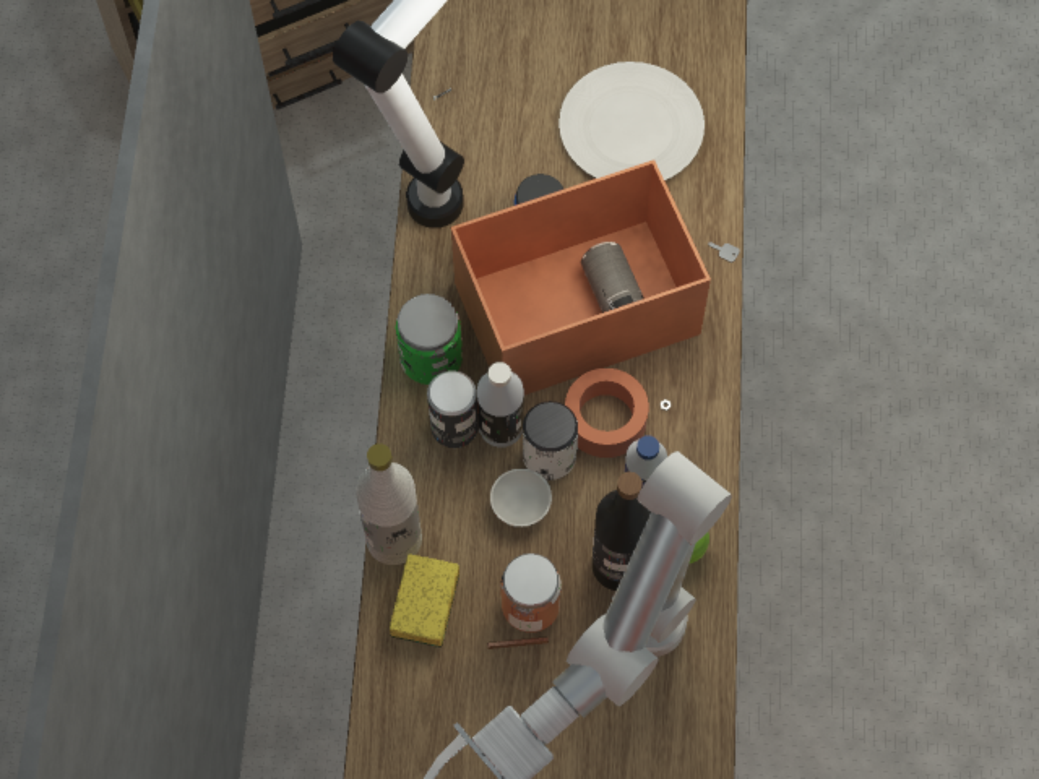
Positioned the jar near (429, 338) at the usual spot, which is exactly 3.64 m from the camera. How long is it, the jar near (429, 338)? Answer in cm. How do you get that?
Depth = 364.0 cm (your figure)
Endpoints: (425, 294), (432, 378)
Apparent span = √((432 - 425)² + (378 - 294)²) = 84 px
Focal length ≈ 2010 px
True span = depth · apparent span / focal length = 364.0 · 84 / 2010 = 15.2 cm
